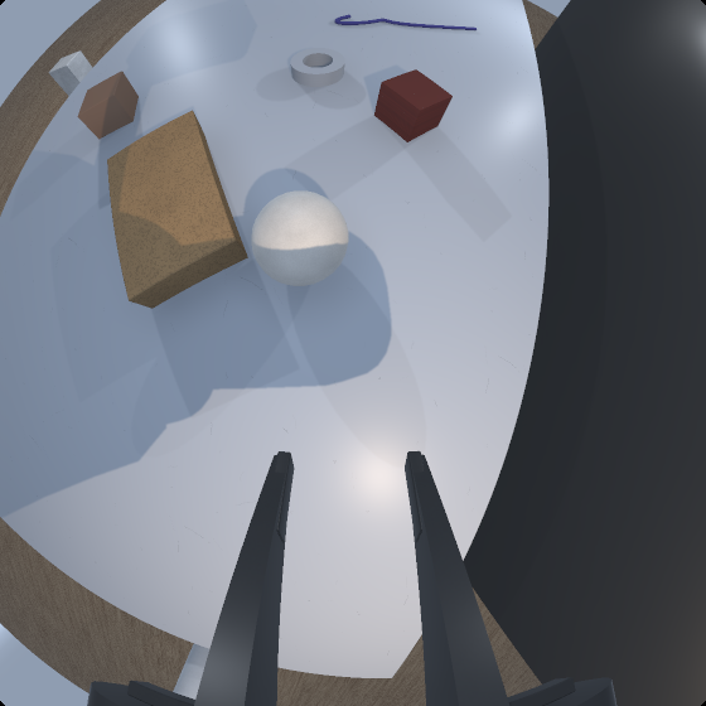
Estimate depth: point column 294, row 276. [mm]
185
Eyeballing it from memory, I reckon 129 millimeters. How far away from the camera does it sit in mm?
185
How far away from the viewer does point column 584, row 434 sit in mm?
372
